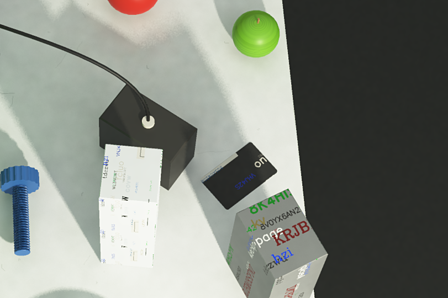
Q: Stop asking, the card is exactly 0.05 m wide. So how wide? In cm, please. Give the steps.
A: Actual size ≈ 5.0 cm (your figure)
Answer: 5.0 cm
